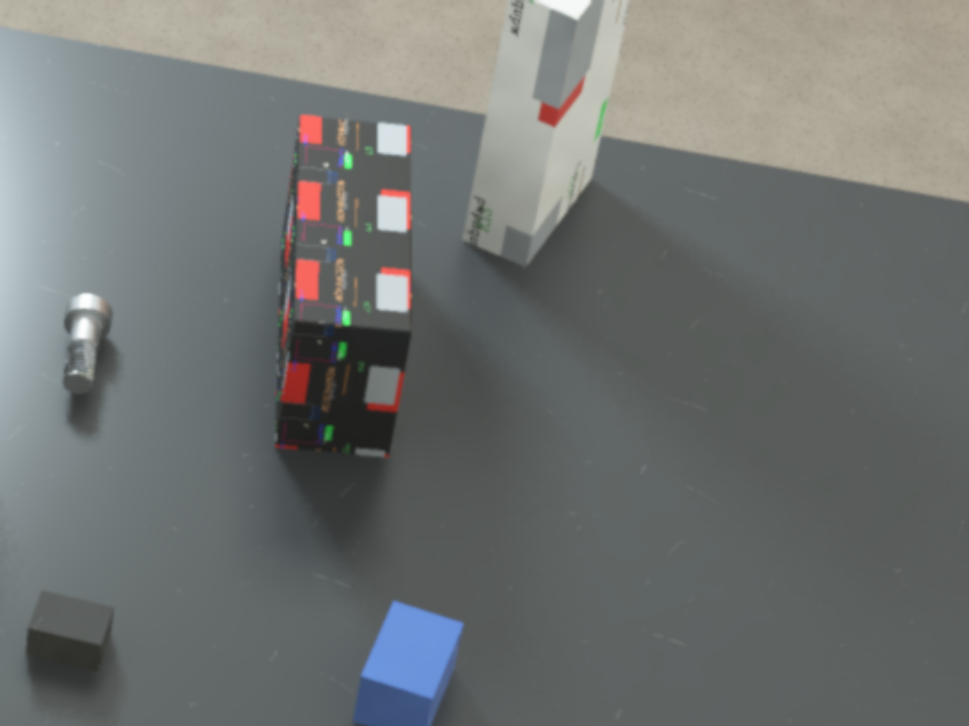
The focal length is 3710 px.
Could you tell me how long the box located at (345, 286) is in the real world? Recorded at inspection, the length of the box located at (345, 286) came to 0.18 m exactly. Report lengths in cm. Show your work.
Physical size = 18.0 cm, as given
So the length is 18.0 cm.
